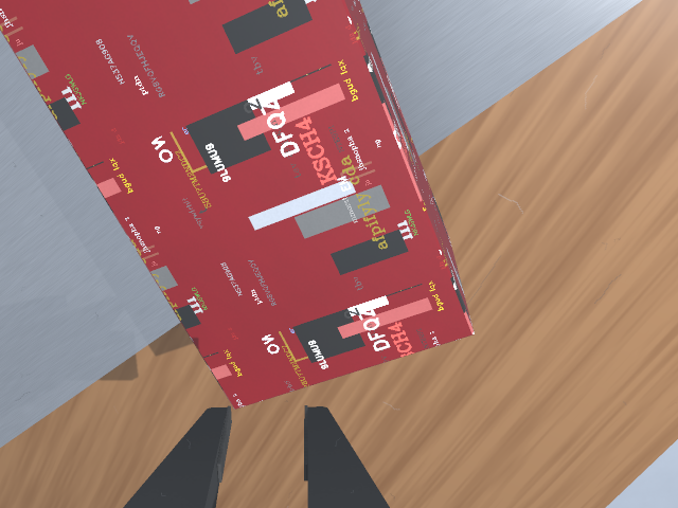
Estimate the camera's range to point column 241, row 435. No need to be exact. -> 15 inches
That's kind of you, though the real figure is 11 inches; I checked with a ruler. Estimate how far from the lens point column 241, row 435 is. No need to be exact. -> 11 inches
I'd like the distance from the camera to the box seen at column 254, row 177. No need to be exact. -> 6 inches
